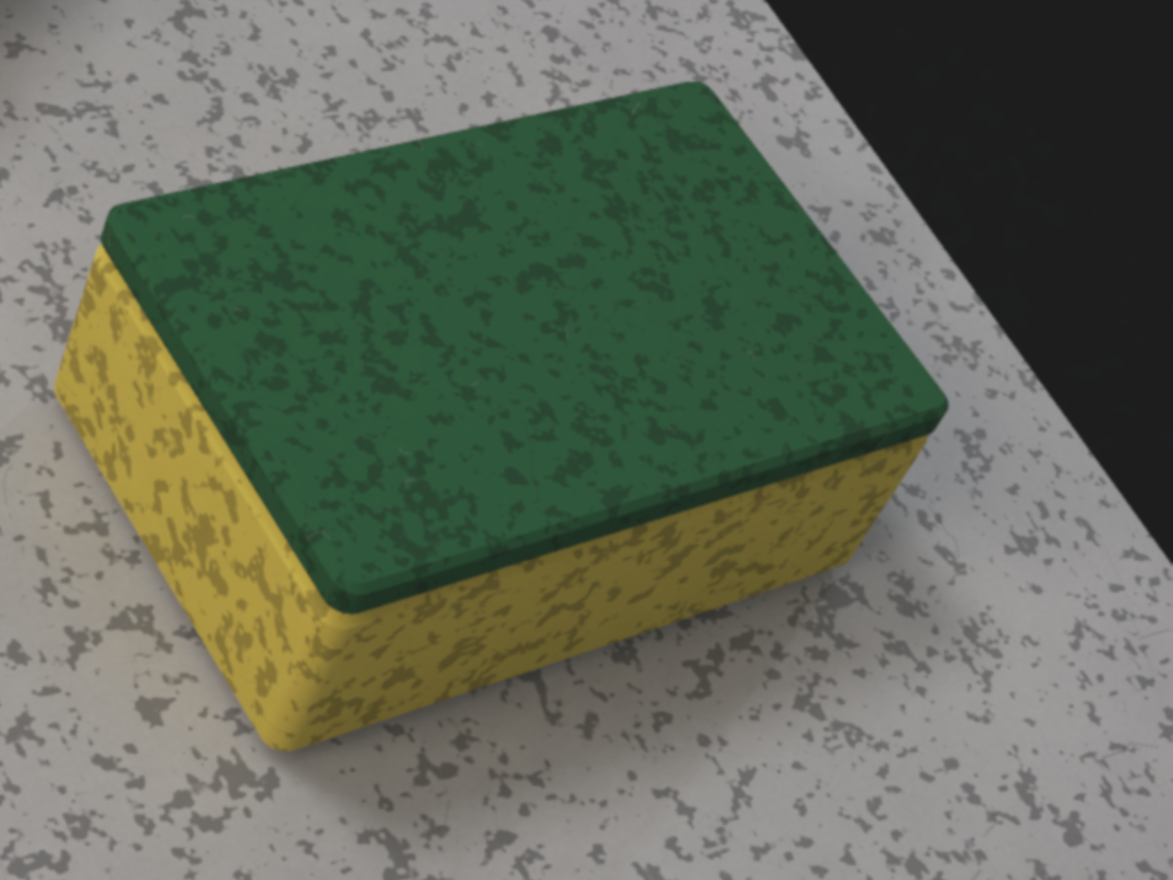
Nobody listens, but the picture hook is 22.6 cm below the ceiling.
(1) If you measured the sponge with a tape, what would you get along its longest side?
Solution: about 10.5 cm
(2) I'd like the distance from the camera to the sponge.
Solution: about 38.6 cm
